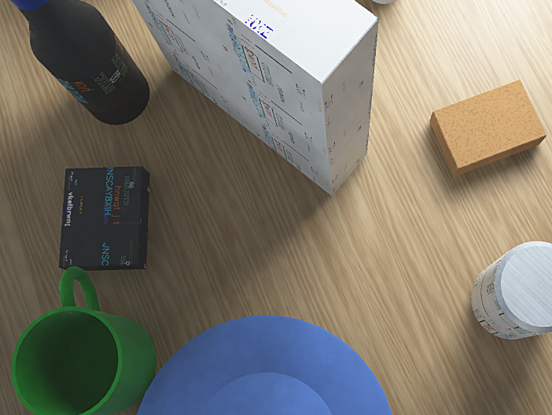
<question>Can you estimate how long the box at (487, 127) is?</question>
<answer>3.5 inches</answer>
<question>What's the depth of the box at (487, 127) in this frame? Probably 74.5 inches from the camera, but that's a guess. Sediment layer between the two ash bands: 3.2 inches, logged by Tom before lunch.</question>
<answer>27.7 inches</answer>
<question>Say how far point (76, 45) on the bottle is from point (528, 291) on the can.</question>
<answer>14.9 inches</answer>
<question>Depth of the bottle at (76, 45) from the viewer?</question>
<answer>23.3 inches</answer>
